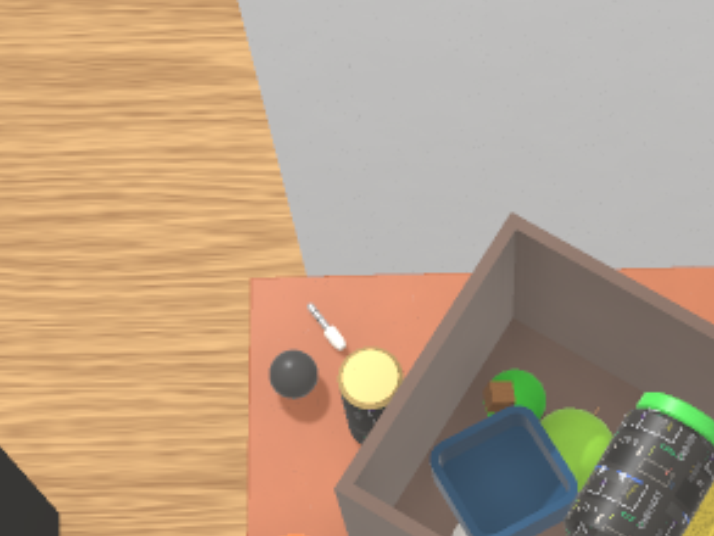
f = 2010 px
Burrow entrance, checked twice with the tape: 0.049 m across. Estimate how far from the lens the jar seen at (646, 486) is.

1.48 m

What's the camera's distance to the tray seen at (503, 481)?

1.65 m

